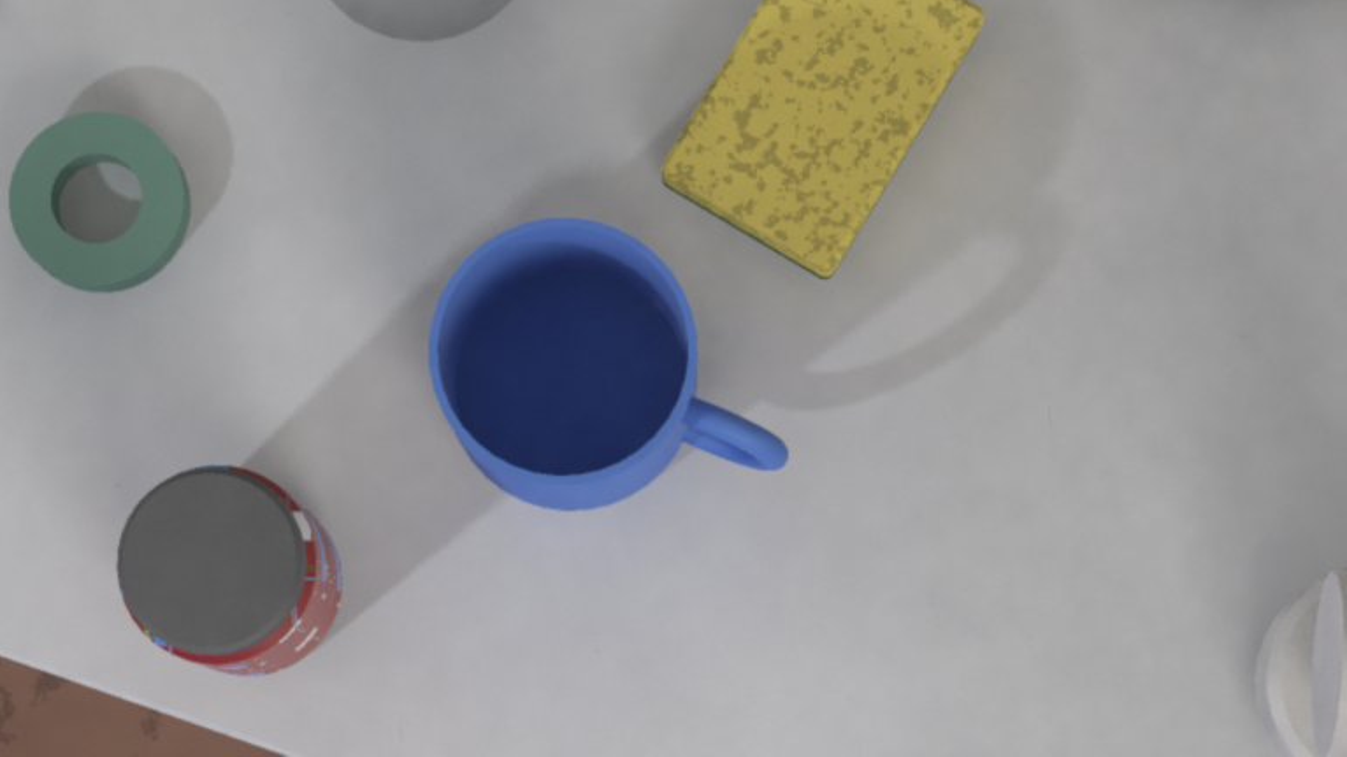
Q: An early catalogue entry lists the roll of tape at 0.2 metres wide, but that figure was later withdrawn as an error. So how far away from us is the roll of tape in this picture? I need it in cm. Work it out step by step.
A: Physical span: about 6.4 cm
Endpoints: (35, 138), (164, 267)
Apparent span = sqrt((164 - 35)^2 + (267 - 138)^2) = 182 px
Focal length: about 3900 px
Distance = focal length * physical span / apparent span = 3900 * 6.4 / 182 = 137.1 cm
